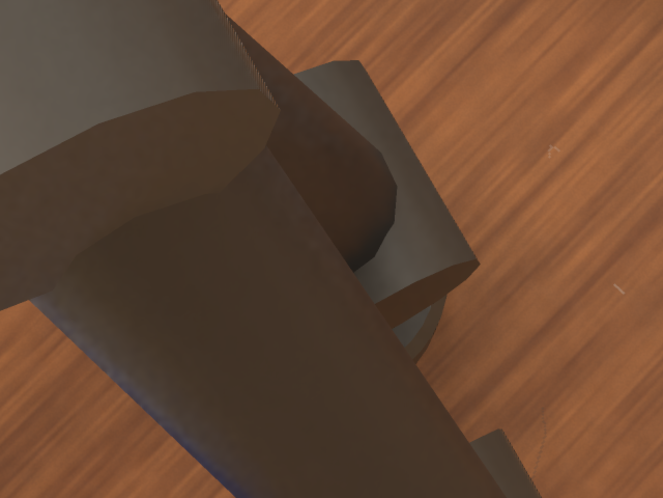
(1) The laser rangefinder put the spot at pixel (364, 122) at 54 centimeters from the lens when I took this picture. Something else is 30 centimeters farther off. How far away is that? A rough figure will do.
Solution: 84 centimeters
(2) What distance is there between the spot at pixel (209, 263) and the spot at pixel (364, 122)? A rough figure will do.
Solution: about 24 centimeters
